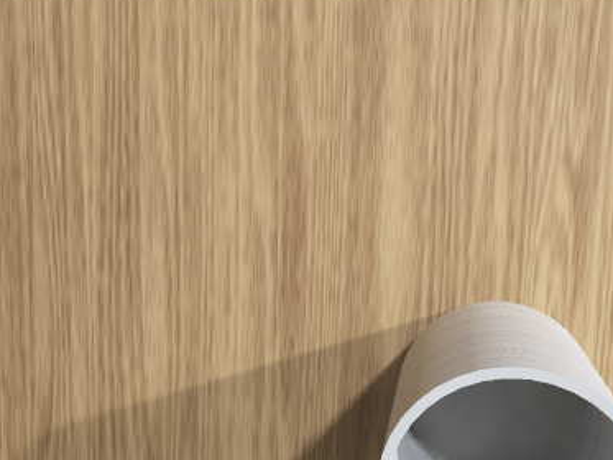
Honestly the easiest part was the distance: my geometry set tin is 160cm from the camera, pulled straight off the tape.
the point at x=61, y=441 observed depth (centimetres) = 30.5
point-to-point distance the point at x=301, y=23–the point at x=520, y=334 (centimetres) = 13.4
